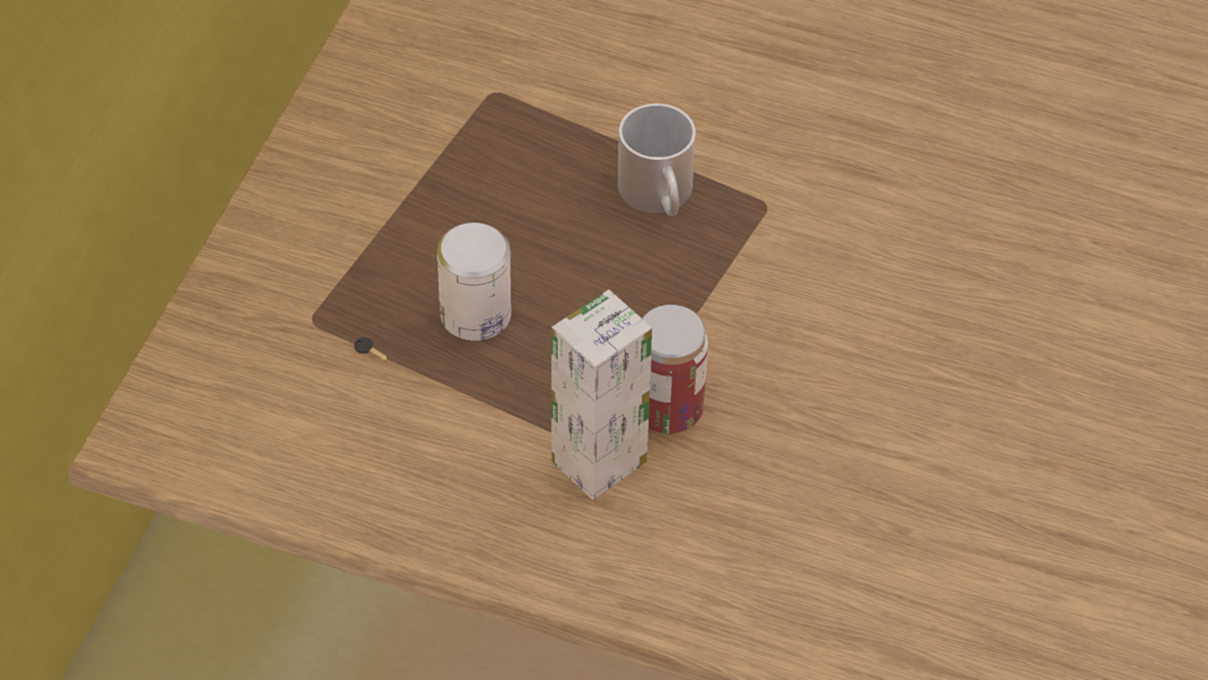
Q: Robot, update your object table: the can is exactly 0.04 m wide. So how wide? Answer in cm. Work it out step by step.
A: True size ≈ 4.0 cm, as given
There's nothing to calculate: the width is 4.0 cm.
